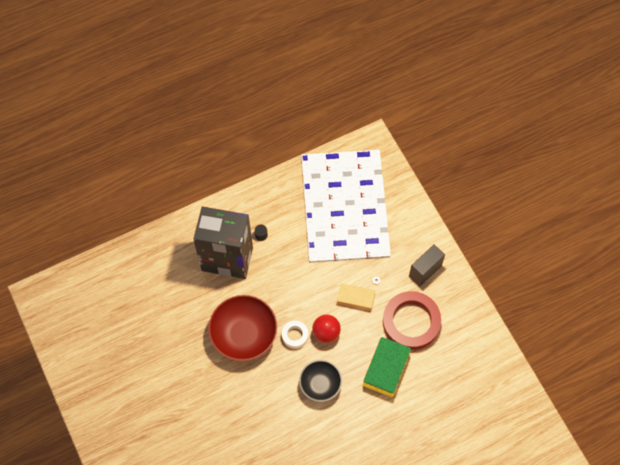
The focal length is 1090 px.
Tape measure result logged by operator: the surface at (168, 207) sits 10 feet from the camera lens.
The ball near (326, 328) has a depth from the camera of 6.6 feet.
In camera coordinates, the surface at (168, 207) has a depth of 10 feet.
